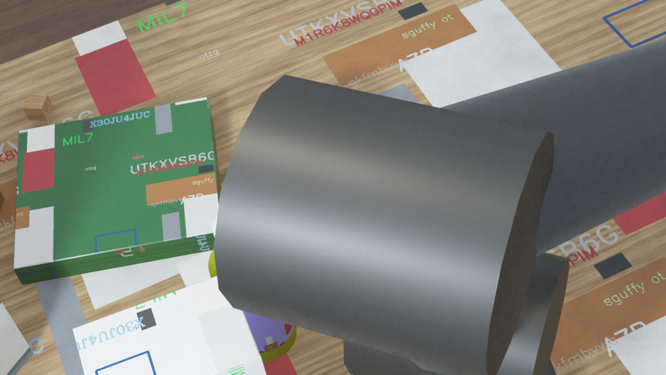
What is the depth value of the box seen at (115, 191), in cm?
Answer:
94
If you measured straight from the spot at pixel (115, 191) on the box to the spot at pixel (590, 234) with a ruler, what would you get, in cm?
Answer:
40
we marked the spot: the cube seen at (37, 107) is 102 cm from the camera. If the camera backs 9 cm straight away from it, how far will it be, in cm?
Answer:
111
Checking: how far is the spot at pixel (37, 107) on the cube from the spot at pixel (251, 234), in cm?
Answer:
63
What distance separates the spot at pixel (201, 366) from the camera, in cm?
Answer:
66
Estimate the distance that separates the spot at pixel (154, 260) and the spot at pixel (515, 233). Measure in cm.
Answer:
54
